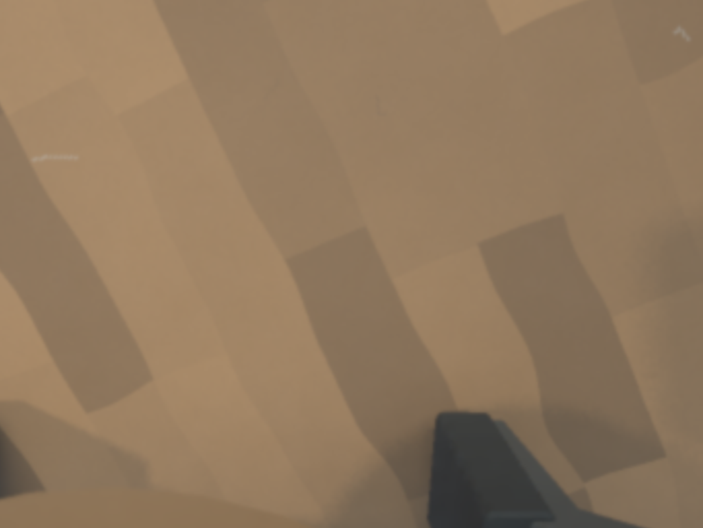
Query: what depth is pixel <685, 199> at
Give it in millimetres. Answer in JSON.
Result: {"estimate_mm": 108}
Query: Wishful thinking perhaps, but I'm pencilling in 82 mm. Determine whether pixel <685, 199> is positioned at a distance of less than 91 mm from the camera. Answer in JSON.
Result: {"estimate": false}
